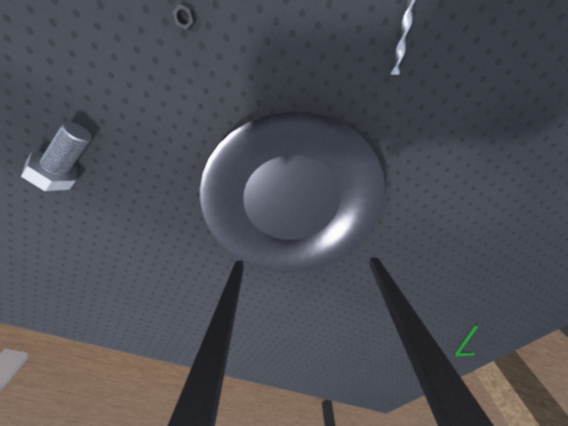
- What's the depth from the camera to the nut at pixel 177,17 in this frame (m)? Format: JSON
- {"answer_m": 0.132}
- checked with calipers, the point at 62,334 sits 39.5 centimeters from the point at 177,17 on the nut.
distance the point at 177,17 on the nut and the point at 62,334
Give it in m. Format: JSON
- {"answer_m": 0.395}
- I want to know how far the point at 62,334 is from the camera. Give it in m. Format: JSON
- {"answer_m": 0.313}
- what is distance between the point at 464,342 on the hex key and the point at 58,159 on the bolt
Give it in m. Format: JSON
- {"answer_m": 0.502}
